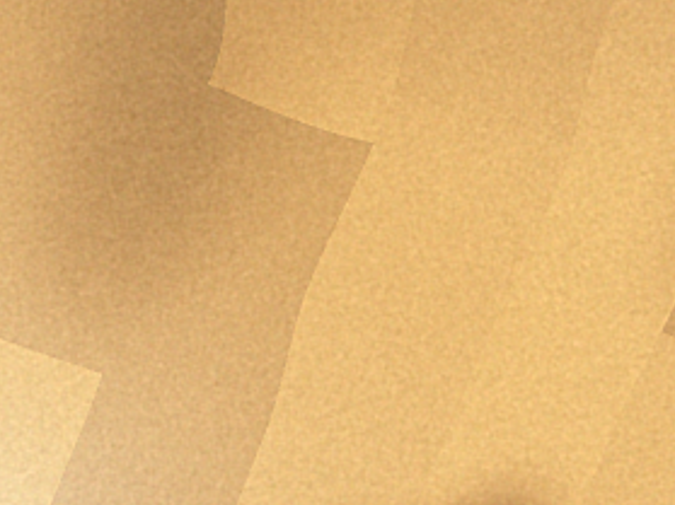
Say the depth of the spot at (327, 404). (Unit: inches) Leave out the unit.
7
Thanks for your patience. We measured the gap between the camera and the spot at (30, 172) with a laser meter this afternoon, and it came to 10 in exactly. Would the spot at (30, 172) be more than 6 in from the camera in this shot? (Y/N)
Y
